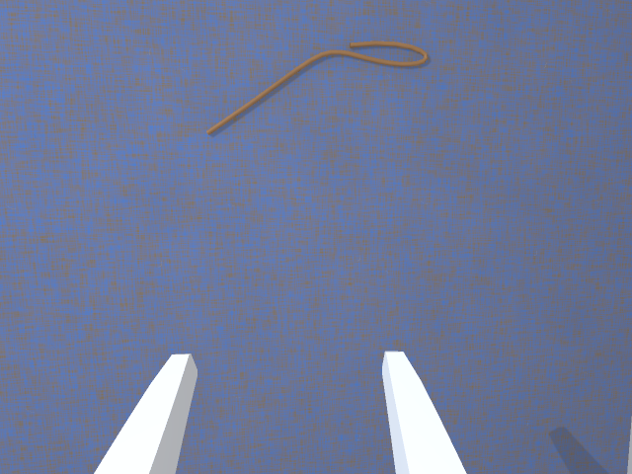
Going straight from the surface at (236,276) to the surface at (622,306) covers 401 millimeters.
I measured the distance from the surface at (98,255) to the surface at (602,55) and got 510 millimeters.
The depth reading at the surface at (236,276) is 344 millimeters.
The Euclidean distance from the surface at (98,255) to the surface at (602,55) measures 510 millimeters.
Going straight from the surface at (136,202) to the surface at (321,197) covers 163 millimeters.
